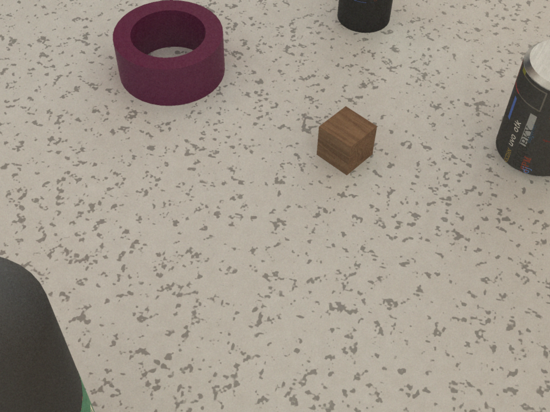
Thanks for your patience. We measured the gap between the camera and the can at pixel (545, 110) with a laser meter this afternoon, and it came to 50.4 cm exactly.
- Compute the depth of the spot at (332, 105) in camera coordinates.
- 59.8 cm
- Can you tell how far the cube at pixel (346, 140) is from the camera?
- 53.4 cm
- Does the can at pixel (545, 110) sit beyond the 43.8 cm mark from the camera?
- Yes
